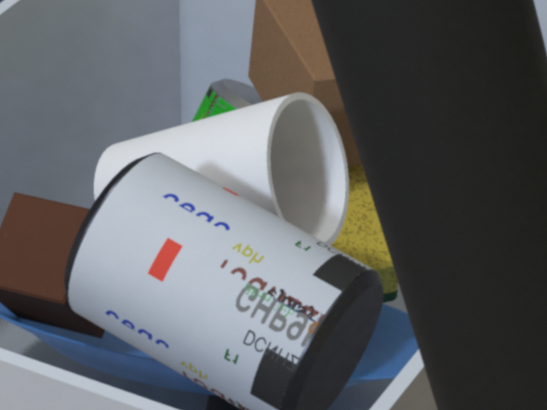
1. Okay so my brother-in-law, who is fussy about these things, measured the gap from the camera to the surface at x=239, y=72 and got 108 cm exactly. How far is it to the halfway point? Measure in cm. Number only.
54
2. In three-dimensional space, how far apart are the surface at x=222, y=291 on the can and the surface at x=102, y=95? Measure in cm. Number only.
29
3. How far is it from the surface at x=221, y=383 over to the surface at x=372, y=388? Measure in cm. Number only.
20
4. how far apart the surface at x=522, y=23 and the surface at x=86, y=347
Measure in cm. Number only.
36
